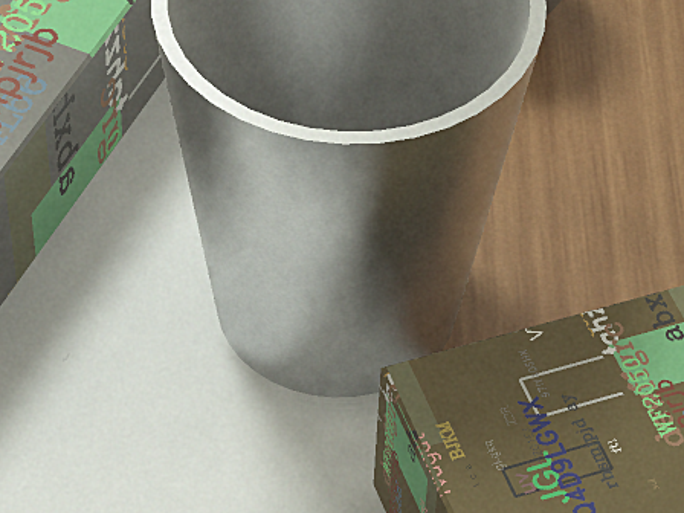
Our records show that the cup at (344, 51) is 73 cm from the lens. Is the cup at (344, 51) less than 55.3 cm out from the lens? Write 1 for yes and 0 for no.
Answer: 0
